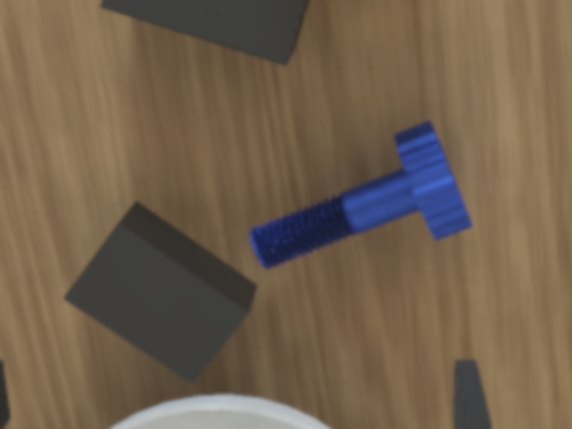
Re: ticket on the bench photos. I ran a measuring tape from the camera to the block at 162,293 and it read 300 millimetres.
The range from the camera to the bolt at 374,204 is 281 millimetres.
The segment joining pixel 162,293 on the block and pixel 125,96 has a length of 67 millimetres.
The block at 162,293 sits 300 millimetres from the camera.
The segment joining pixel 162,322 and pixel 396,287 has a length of 82 millimetres.
